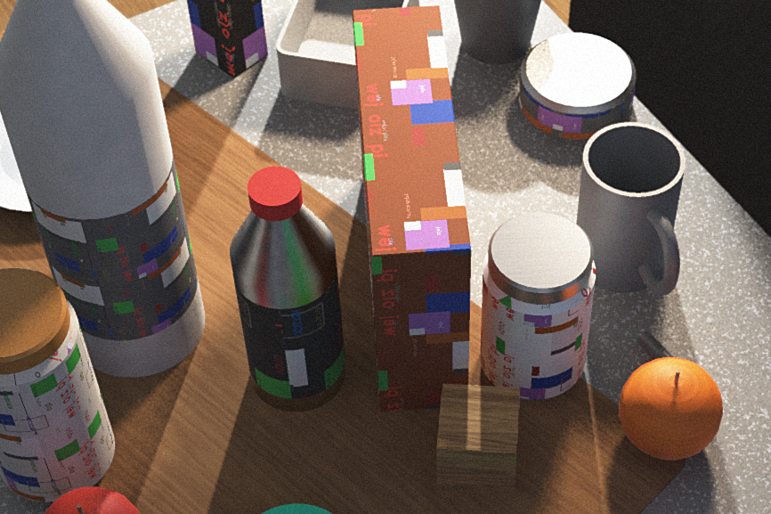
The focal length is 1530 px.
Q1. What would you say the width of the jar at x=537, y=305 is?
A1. 2.6 inches

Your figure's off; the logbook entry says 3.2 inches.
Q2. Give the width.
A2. 3.2 inches

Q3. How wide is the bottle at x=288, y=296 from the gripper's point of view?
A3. 2.9 inches

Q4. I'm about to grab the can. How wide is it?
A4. 4 inches

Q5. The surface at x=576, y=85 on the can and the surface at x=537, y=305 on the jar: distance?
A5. 12.8 inches

